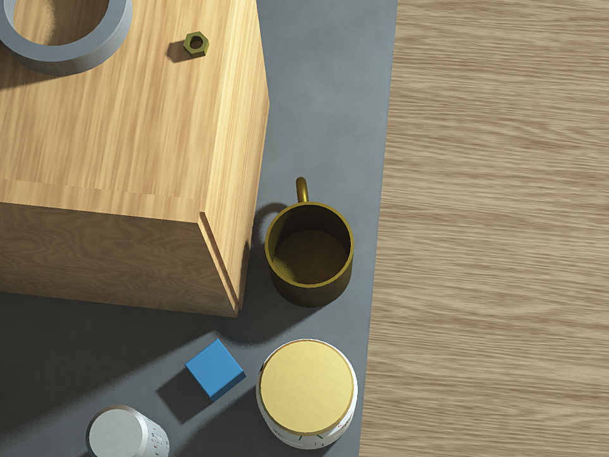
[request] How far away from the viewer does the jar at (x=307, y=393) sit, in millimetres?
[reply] approximately 911mm
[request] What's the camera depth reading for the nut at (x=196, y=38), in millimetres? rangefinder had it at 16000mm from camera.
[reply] About 768mm, going by the photo. Is 16000mm a typo?
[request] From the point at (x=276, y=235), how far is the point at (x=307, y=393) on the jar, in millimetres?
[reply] approximately 180mm
